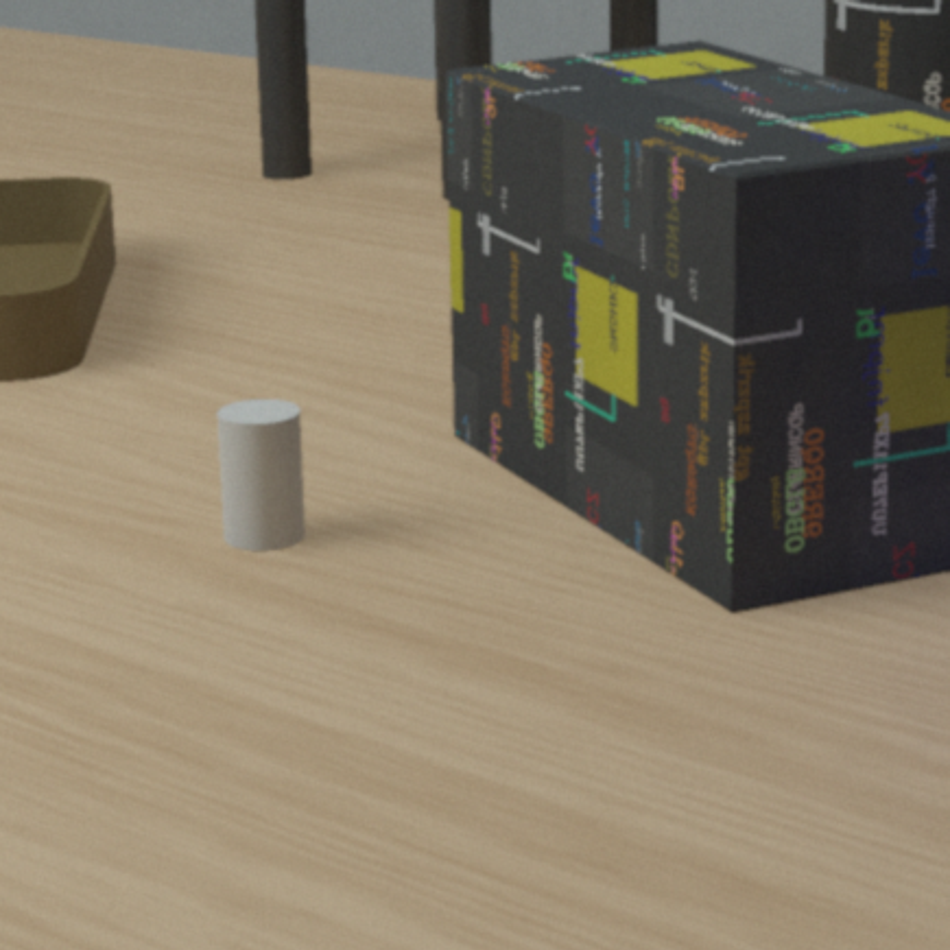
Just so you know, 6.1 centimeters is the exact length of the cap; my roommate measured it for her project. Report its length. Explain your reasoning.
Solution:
True size ≈ 6.1 cm (from the question)
Answer: 6.1 cm
